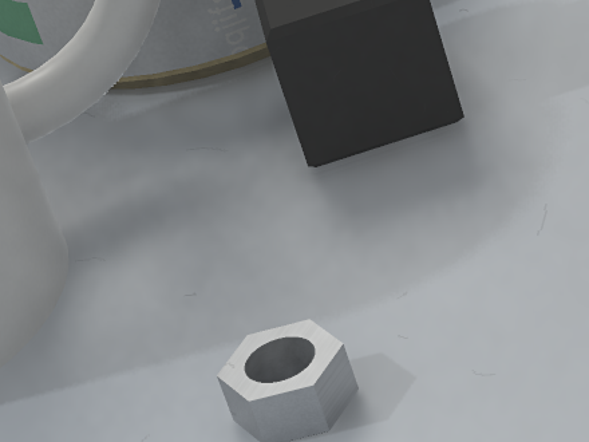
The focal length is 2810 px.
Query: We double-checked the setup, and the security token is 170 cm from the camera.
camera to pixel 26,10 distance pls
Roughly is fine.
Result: 48 cm
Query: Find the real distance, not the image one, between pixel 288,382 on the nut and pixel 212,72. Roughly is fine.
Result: 11 cm
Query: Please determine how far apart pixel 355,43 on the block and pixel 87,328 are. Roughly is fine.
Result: 6 cm
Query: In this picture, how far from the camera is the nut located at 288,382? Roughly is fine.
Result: 39 cm
